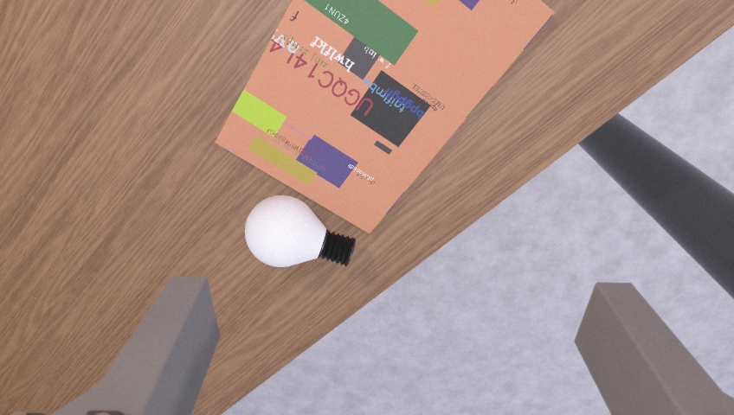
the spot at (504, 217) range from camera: 1392 millimeters
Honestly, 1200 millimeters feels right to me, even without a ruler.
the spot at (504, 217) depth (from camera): 1392 millimeters
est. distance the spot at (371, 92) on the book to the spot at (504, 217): 1156 millimeters
